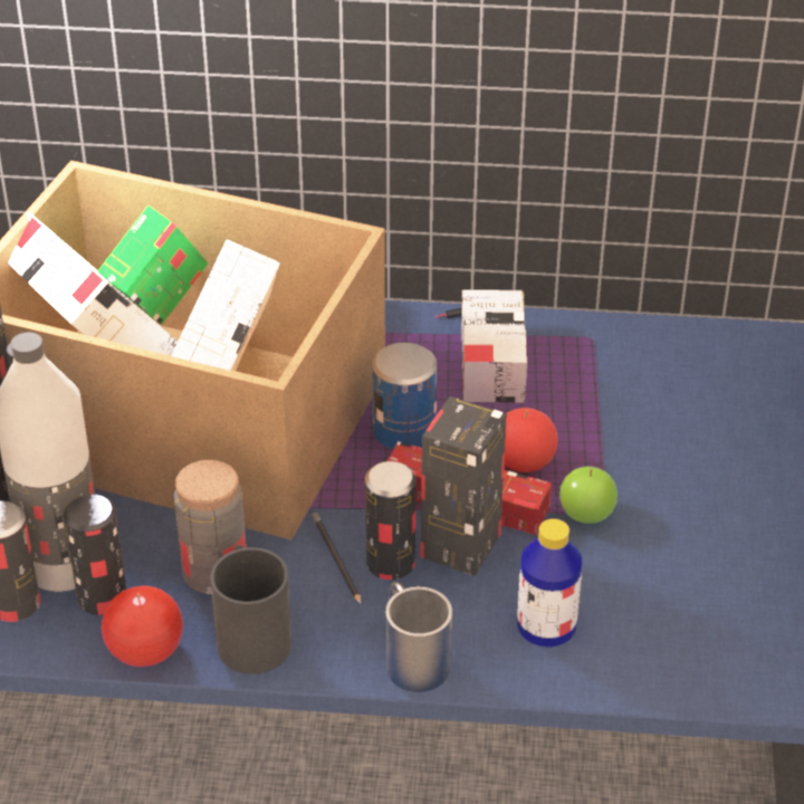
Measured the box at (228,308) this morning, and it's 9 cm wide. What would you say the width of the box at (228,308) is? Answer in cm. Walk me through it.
Physical size = 9.0 cm (as stated)
No estimate is needed, so the answer is 9.0 cm.
